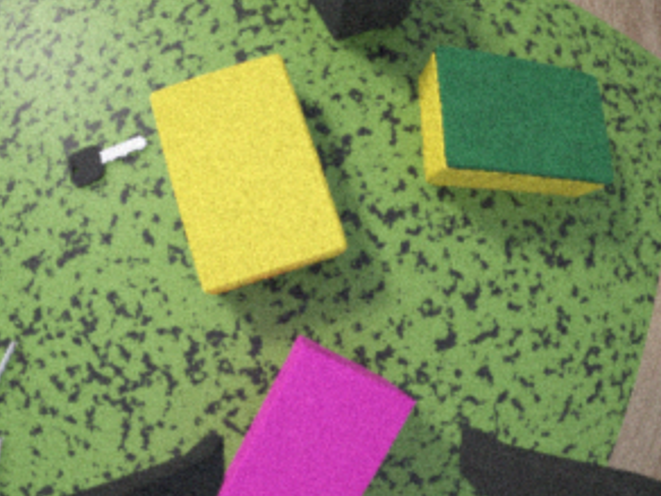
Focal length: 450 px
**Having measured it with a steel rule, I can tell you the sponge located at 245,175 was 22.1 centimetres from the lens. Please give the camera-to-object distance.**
In camera coordinates, the sponge located at 245,175 has a depth of 22.1 centimetres.

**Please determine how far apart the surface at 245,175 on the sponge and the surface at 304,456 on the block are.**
The direct distance between the surface at 245,175 on the sponge and the surface at 304,456 on the block works out to 13.5 centimetres.

